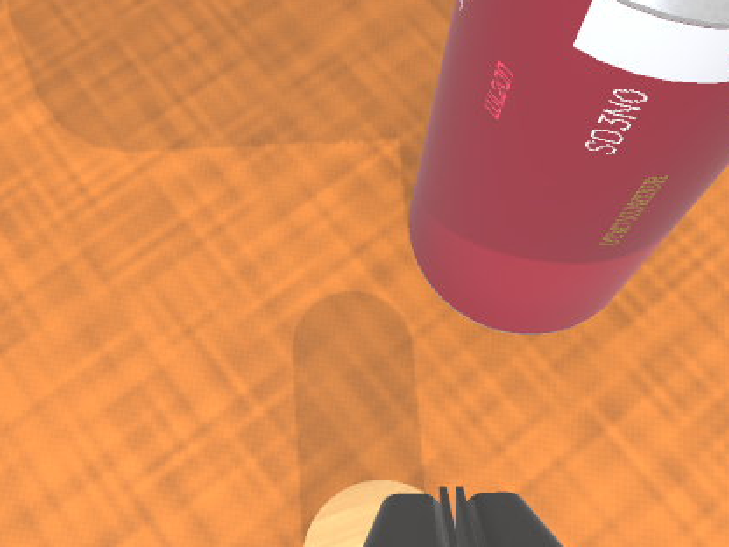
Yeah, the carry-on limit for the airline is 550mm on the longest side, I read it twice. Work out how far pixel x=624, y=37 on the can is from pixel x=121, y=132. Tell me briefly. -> Approximately 158mm.
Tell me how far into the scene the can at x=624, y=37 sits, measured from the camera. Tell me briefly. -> 124mm or so.
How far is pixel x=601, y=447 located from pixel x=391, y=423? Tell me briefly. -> 47mm
